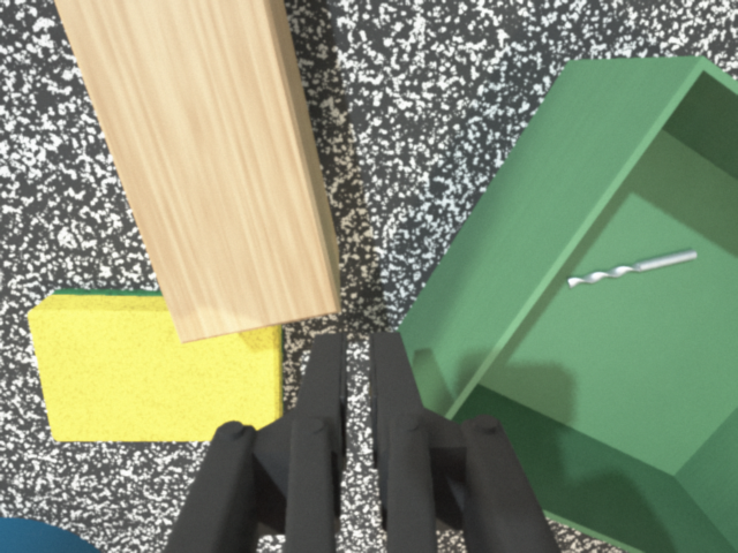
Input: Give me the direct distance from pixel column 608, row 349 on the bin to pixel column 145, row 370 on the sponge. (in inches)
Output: around 8 inches
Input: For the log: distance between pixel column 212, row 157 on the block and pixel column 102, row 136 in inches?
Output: around 4 inches
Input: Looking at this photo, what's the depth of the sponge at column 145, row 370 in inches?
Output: around 9 inches
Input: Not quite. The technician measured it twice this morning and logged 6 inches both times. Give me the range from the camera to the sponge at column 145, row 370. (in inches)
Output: 6 inches
